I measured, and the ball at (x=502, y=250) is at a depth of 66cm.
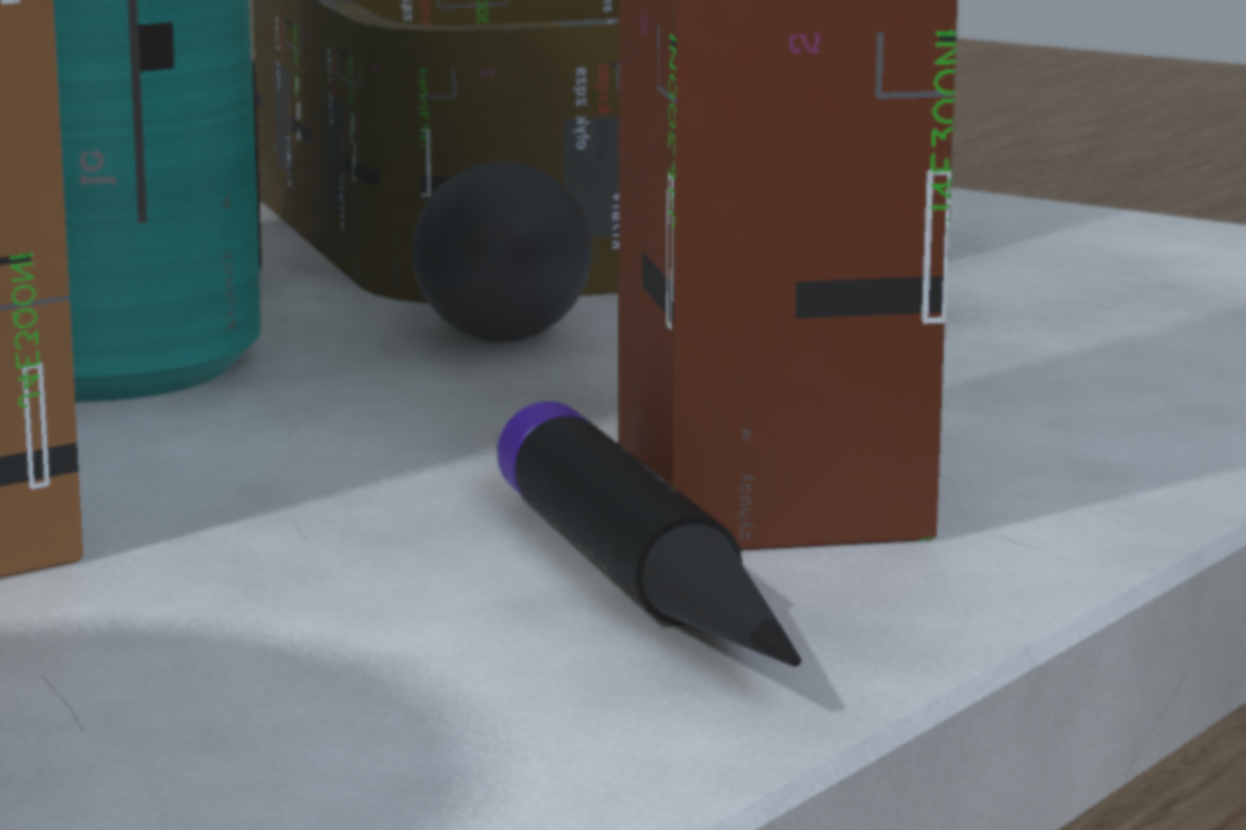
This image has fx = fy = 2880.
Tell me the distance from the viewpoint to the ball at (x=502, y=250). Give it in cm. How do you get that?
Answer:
Depth ≈ 66.0 cm (your figure)
So the depth is 66.0 cm.
